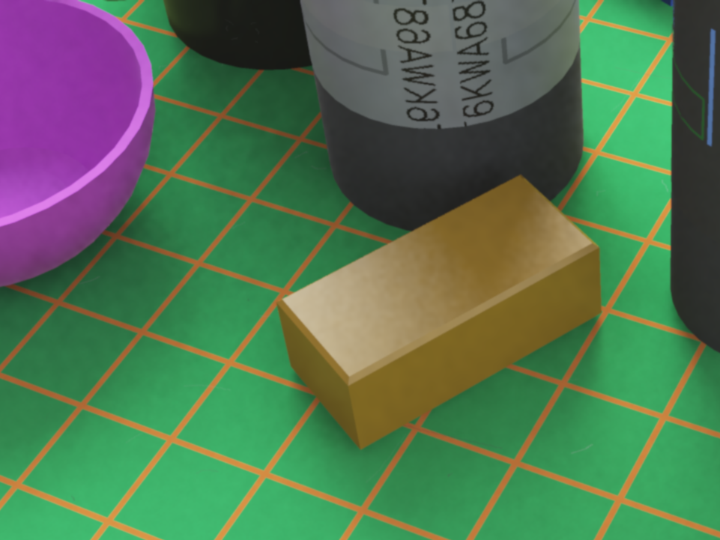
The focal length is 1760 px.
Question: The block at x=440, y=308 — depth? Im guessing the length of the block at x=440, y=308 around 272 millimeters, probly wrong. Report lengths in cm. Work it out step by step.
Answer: True span ≈ 8.1 cm
Opposite edges: (305, 383), (577, 228)
Span in the image = sqrt((577 - 305)^2 + (383 - 228)^2) = 313 px
Depth = focal length * true span / span in the image = 1760 * 8.1 / 313 = 45.5 cm
